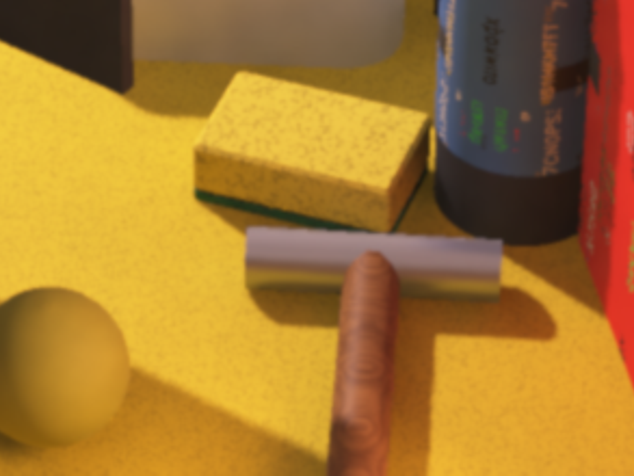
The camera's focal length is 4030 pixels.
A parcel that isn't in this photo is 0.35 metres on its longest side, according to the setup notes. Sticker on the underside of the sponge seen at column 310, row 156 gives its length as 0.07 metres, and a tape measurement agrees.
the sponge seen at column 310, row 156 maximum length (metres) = 0.07
